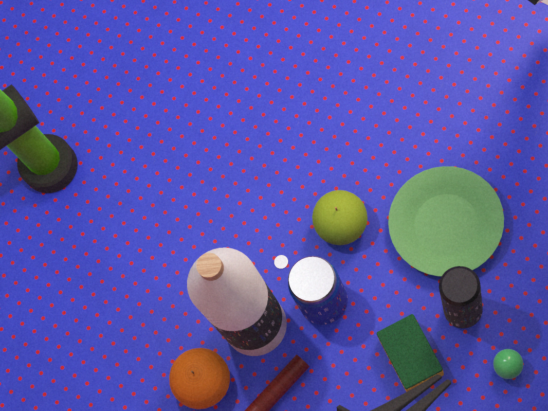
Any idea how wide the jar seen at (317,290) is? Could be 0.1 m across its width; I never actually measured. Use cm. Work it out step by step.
Depth ≈ 181.0 cm
Opposite edges: (295, 301), (339, 279)
Size in pixels = √((339 - 295)² + (301 - 279)²) = 49 px
Focal length ≈ 1390 px
Physical size = depth × size in pixels / focal length = 181.0 × 49 / 1390 = 6.4 cm
